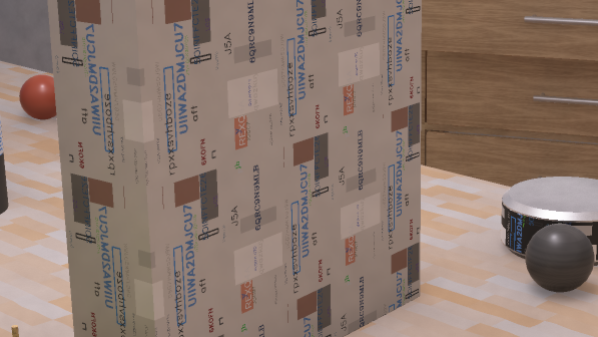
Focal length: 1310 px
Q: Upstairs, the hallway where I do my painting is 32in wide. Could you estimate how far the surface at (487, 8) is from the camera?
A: Along the camera's viewing axis, the surface at (487, 8) is 89in out.
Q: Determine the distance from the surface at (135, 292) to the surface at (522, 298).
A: Taking depth into account, the surface at (135, 292) and the surface at (522, 298) are 10in apart.
